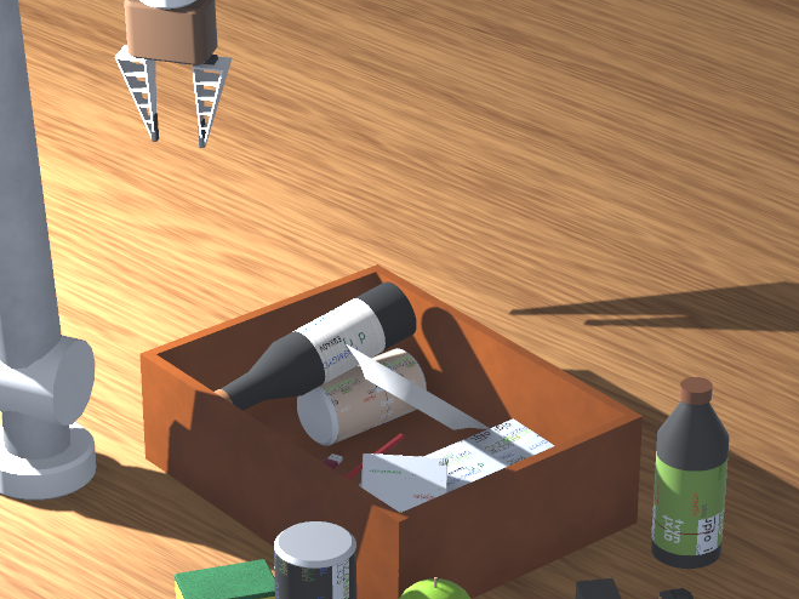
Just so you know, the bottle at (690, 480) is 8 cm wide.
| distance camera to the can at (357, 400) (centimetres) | 373 |
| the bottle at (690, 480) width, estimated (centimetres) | 8 |
